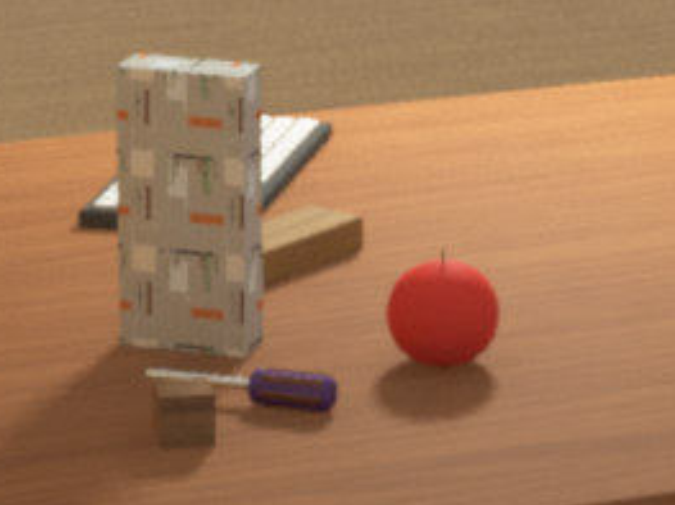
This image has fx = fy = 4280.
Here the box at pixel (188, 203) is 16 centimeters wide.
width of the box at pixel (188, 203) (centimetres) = 16
